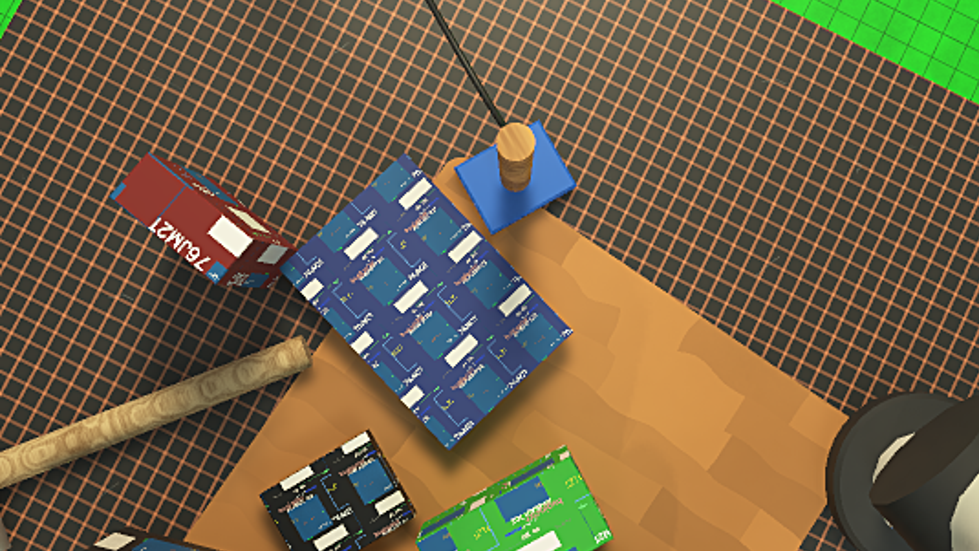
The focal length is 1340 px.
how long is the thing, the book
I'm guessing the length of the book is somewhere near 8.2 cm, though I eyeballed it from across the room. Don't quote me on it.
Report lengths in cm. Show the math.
Distance from the camera ≈ 98.5 cm
Edges: (342, 211), (511, 391)
Apparent size = √((511 − 342)² + (391 − 211)²) = 247 px
True size = distance from the camera × apparent size / focal length = 98.5 × 247 / 1340 = 18.2 cm
